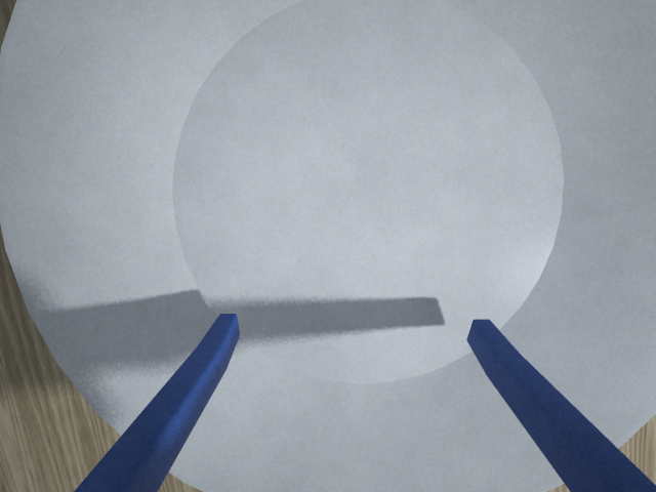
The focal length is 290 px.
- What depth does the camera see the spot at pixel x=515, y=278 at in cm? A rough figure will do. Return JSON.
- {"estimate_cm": 11}
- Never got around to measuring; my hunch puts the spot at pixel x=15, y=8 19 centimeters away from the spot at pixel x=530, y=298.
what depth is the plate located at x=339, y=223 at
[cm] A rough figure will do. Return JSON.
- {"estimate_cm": 11}
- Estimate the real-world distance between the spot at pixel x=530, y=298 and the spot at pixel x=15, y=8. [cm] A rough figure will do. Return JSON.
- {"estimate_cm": 20}
